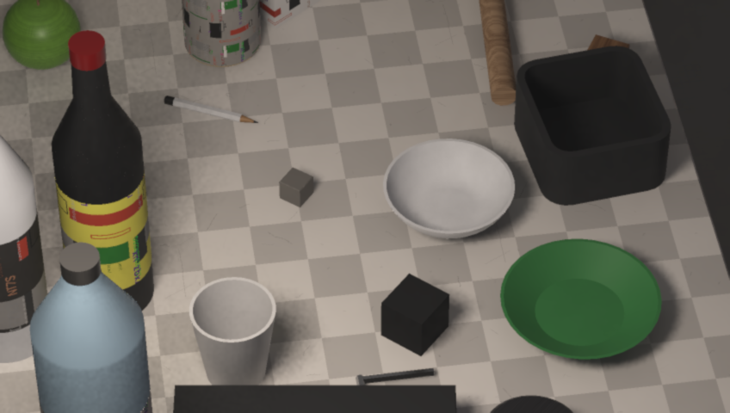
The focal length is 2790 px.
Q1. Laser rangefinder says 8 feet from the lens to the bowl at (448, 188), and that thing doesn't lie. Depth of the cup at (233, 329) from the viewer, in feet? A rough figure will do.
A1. 8

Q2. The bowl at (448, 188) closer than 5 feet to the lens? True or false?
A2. False

